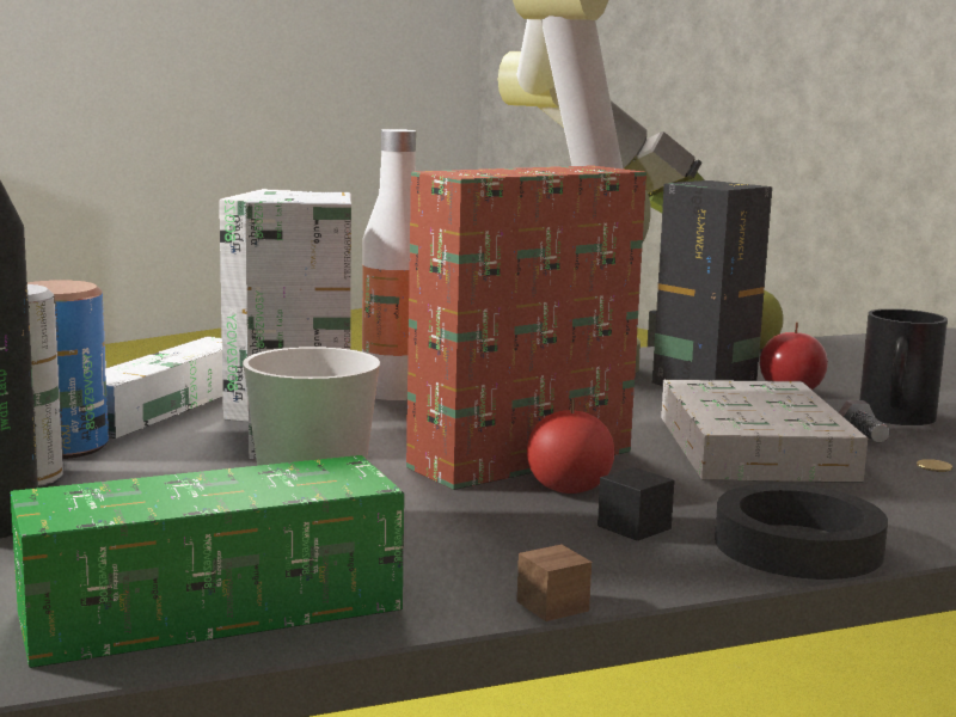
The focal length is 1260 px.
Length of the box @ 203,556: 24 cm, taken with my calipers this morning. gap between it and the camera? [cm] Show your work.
Actual size: about 24.0 cm (as stated)
Edges: (15, 579), (403, 539)
Size in pixels = sqrt((403 - 15)^2 + (579 - 539)^2) = 390 px
Distance from the camera = focal length * actual size / size in pixels = 1260 * 24.0 / 390 = 77.5 cm
